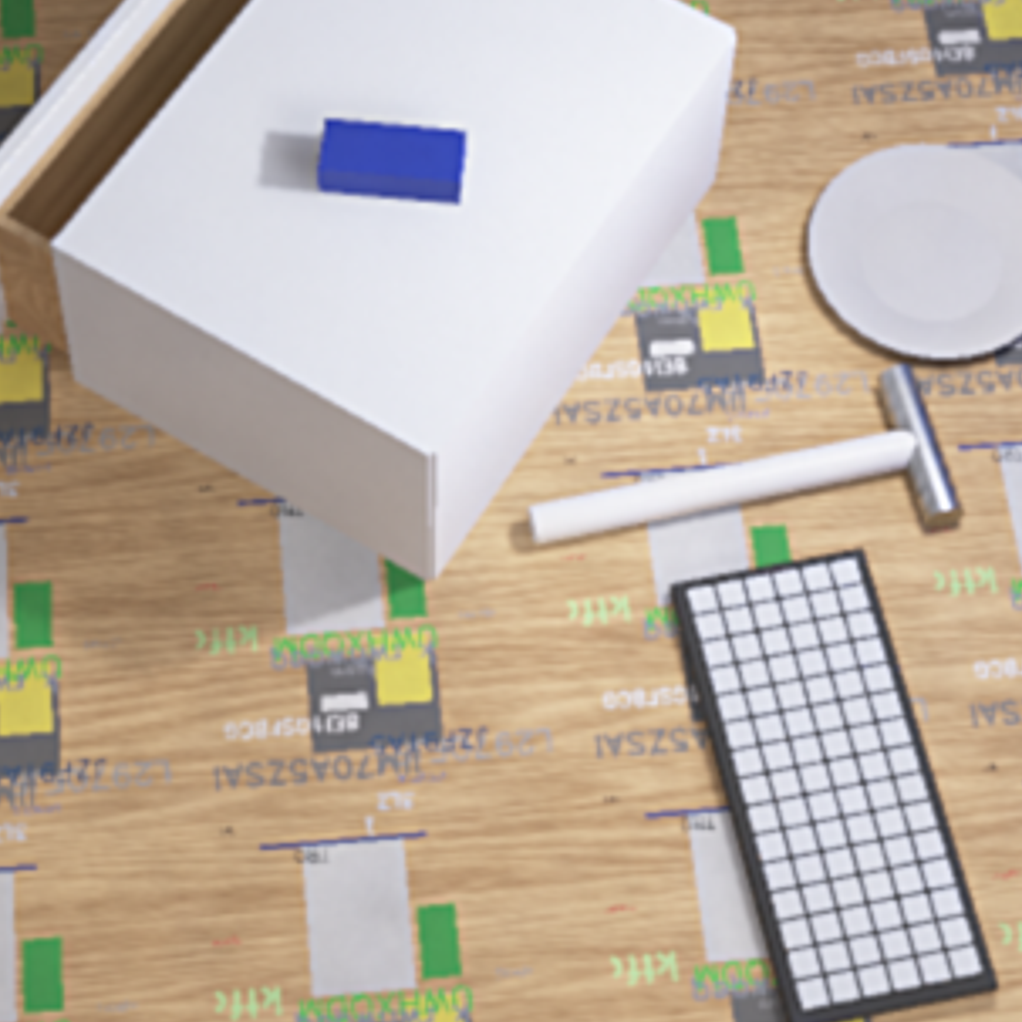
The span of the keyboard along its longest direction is 0.3 metres.
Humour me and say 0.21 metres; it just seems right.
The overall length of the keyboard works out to 0.3 metres.
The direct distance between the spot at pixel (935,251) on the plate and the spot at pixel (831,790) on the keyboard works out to 0.41 metres.
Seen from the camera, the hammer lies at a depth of 2.14 metres.
